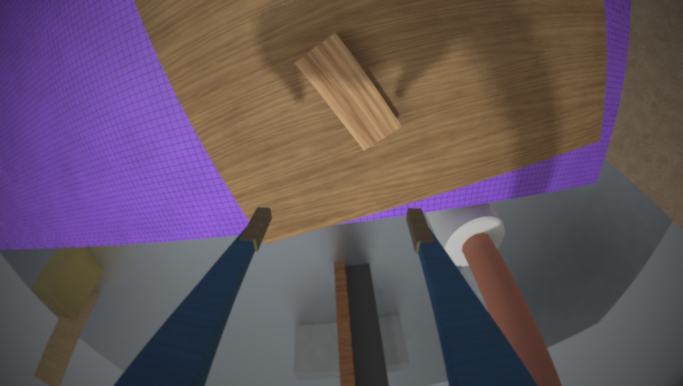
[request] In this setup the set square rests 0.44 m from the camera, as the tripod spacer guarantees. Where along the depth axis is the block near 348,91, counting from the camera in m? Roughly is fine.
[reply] ~0.22 m
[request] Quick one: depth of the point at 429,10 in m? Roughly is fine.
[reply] ~0.2 m
